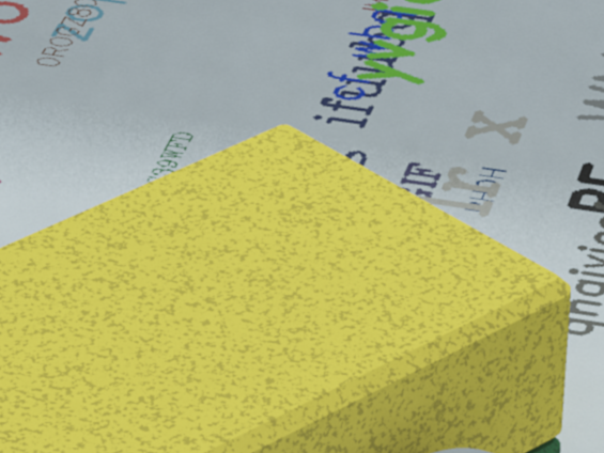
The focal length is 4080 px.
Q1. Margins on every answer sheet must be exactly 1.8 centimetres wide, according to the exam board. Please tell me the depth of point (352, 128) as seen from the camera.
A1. 69.6 centimetres

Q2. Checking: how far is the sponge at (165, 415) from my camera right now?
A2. 55.8 centimetres

